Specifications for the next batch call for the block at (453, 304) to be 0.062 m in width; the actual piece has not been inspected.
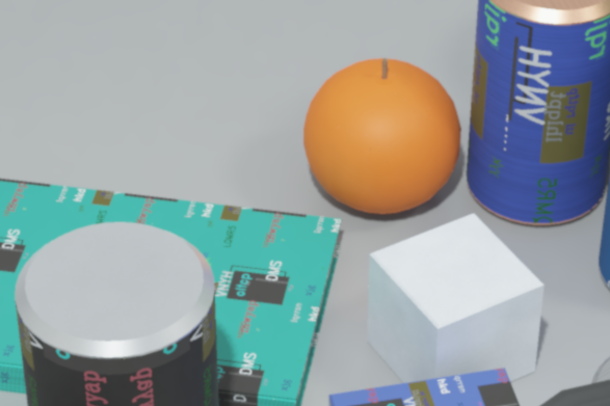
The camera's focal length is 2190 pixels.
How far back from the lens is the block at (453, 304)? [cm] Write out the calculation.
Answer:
True size ≈ 7.5 cm
Edge pixels: (367, 299), (541, 297)
Apparent size = √((541 - 367)² + (299 - 297)²) = 174 px
Distance = focal length × true size / apparent size = 2190 × 7.5 / 174 = 94.4 cm
